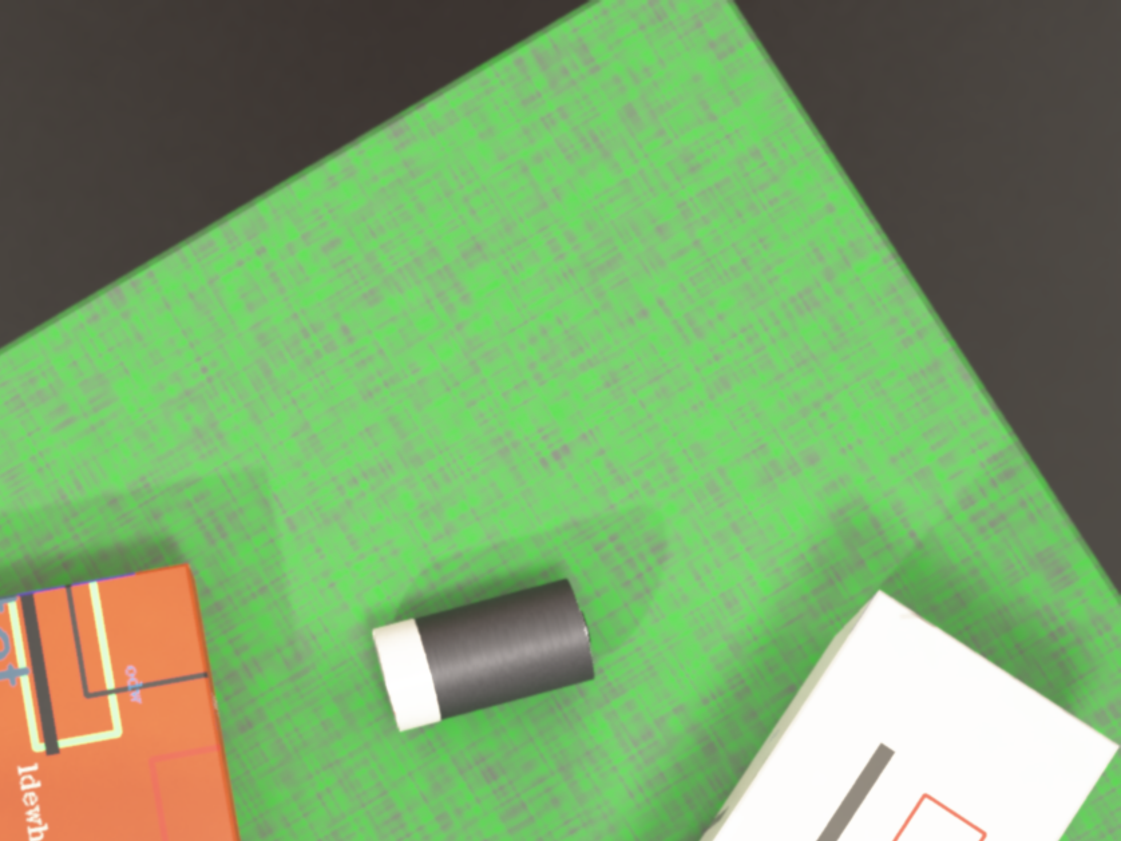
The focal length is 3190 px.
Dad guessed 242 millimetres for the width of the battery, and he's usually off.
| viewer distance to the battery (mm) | 772 |
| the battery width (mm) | 25 |
